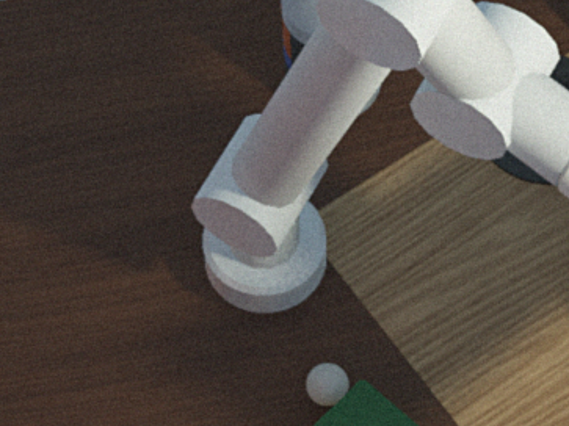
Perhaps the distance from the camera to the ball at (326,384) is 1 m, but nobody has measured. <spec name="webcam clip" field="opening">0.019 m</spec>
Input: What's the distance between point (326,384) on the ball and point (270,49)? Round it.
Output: 0.3 m
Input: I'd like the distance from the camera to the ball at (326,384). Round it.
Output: 1.7 m
